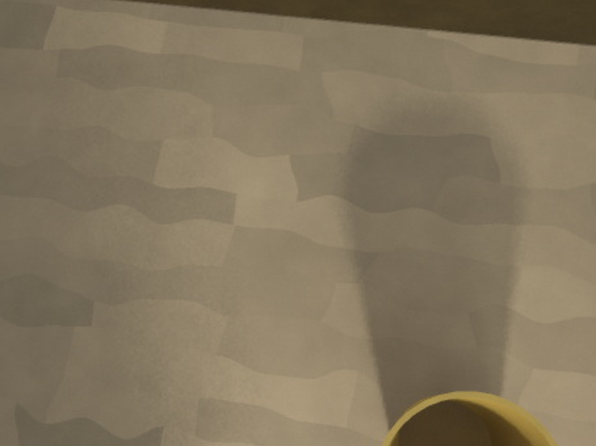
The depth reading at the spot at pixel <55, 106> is 19.4 inches.
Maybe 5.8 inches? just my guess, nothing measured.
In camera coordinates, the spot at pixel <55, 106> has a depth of 19.4 inches.
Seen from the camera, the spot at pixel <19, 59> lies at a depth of 19.7 inches.
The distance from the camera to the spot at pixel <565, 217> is 17.6 inches.
